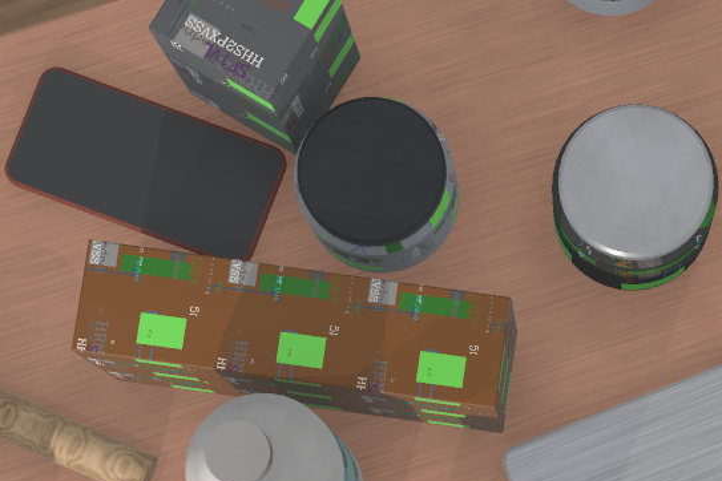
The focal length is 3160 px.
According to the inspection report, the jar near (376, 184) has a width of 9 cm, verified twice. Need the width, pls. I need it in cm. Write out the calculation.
Real span = 9.0 cm (from the question)
No estimate is needed, so the answer is 9.0 cm.
